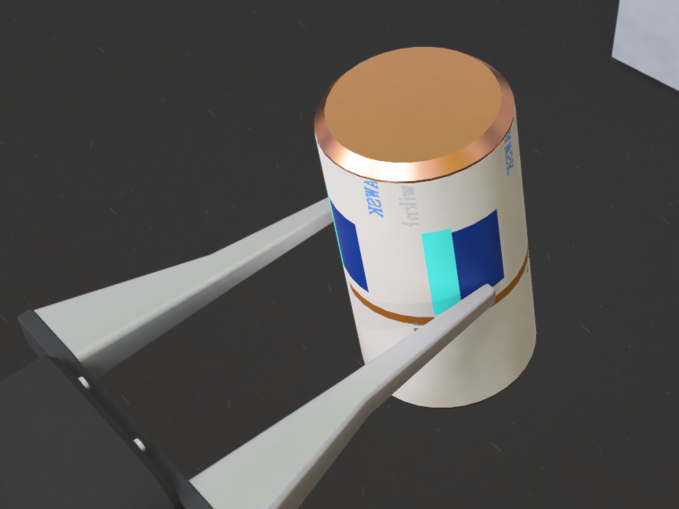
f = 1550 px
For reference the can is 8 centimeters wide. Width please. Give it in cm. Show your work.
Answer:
True size = 8.0 cm, as given
There's nothing to calculate: the width is 8.0 cm.
